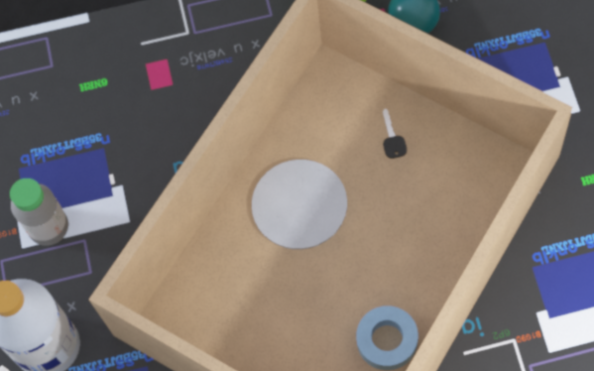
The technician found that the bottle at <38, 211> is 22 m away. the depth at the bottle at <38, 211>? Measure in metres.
Roughly 1.35 m. The 22 m figure must have the wrong number or unit.
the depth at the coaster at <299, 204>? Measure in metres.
approximately 1.41 m
